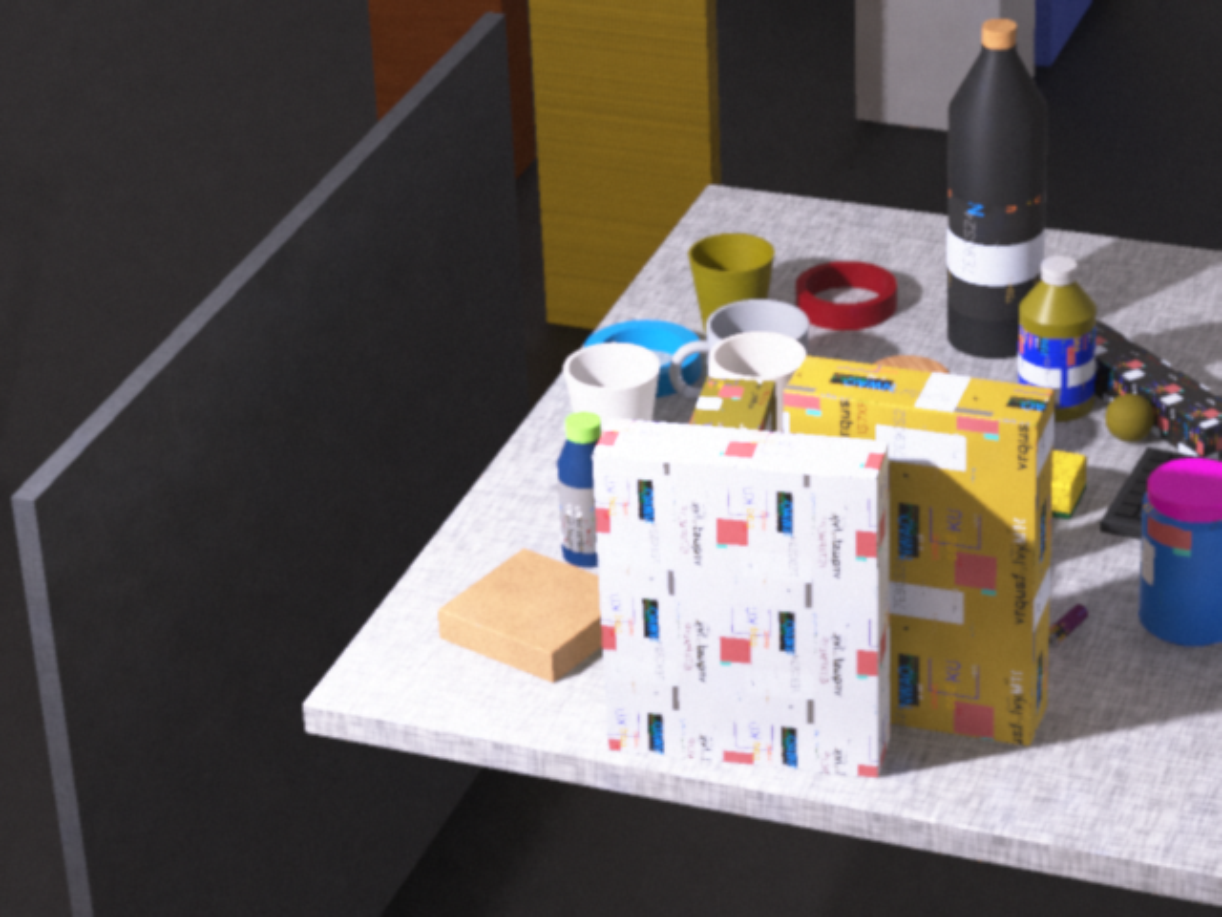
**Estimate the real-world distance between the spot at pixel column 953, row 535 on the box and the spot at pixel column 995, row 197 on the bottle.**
Approx. 0.6 metres

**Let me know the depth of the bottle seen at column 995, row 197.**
Approx. 3.22 metres

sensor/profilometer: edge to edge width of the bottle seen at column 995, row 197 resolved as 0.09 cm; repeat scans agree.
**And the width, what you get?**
0.09 cm can't be right. It looks like about 0.09 metres.

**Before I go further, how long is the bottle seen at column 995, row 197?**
Approx. 0.32 metres

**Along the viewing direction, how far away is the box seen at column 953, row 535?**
Approx. 2.7 metres

